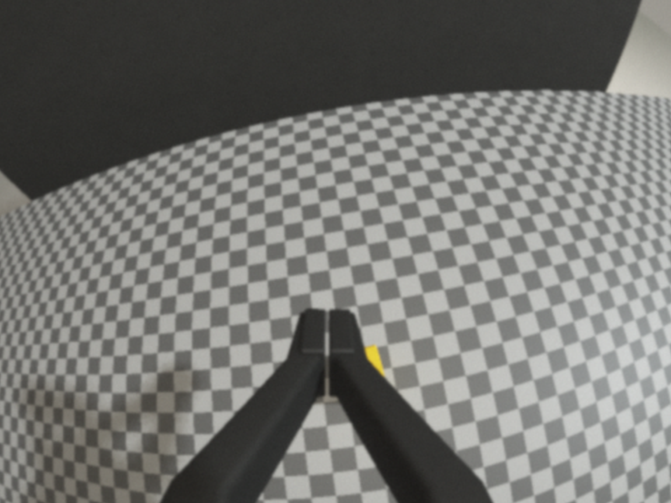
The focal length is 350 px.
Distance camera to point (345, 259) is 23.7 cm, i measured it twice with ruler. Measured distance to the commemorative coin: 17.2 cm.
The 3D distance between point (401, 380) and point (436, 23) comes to 55.5 cm.
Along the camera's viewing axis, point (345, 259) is 23.7 cm out.
